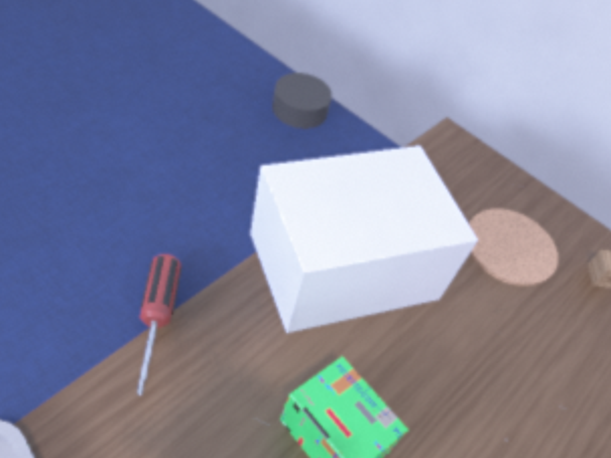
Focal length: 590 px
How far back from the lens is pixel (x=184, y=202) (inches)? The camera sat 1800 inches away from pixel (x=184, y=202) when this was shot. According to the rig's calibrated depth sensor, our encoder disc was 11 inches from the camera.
That 1800 inches doesn't fit this picture. I'd estimate 20 inches.
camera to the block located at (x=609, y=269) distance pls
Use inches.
20 inches.
